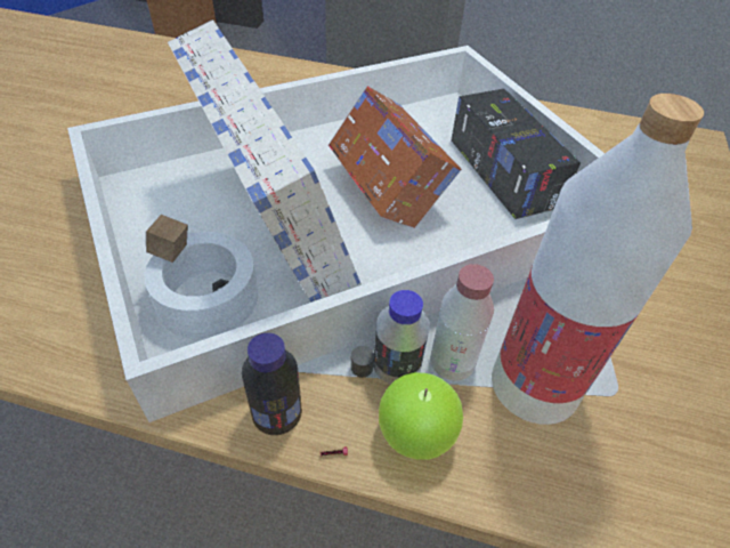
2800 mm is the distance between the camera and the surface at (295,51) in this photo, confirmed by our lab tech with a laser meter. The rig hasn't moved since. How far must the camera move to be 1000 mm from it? 1800 mm
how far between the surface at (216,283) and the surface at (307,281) around 152 mm
